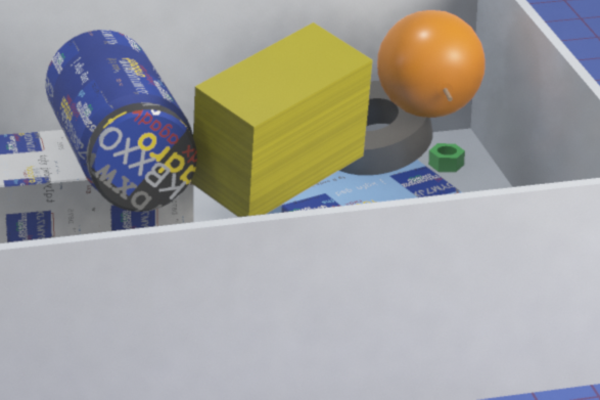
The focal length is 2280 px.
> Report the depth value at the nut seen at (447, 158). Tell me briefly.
About 1398 millimeters.
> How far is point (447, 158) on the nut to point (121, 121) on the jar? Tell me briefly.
roughly 304 millimeters
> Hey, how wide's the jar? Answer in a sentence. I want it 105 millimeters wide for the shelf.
I'd estimate 58 millimeters.
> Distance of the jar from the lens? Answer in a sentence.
That's 1157 millimeters.
